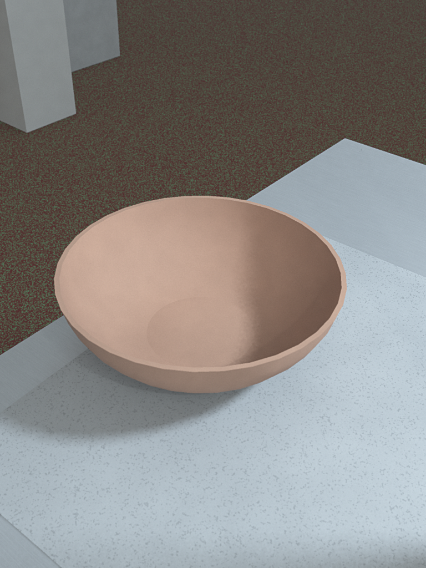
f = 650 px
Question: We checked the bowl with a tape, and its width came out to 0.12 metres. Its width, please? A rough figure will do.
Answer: The stated value is 0.12 metres.

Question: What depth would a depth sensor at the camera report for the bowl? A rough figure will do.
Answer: The depth is 0.33 metres.

